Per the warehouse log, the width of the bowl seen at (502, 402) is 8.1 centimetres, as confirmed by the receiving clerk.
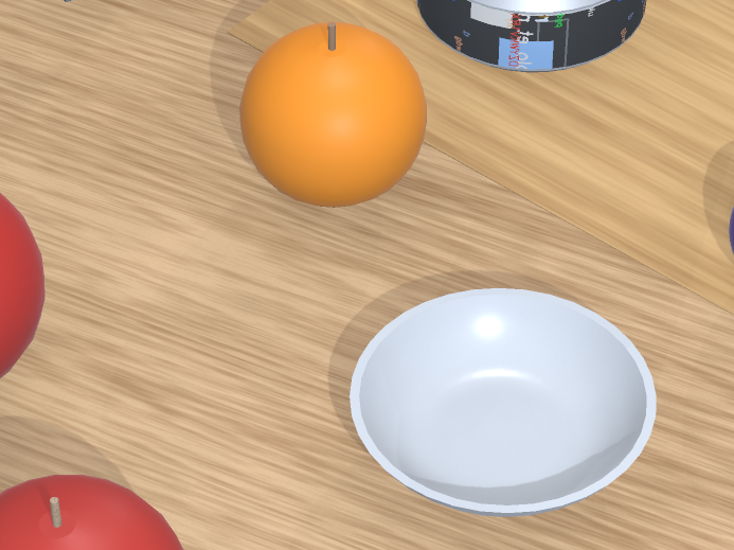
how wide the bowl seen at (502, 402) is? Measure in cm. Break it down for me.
Actual span ≈ 8.1 cm, as given
No estimate is needed, so the answer is 8.1 cm.
